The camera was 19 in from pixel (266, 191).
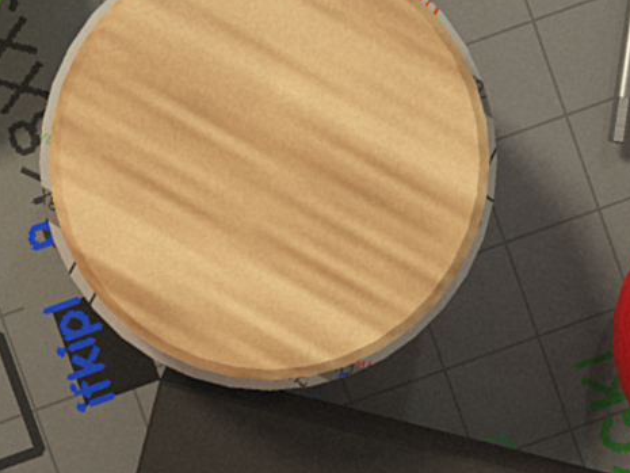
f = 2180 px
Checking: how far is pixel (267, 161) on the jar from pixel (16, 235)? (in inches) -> 5.9
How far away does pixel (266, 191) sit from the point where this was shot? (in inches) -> 19
